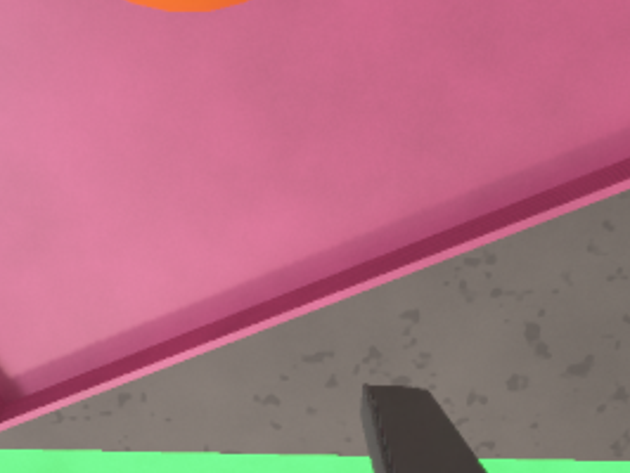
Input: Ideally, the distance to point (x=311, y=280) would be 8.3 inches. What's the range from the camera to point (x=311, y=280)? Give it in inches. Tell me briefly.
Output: Its depth is about 9.7 inches.
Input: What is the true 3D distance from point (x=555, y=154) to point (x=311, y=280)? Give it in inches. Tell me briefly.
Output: roughly 2.9 inches
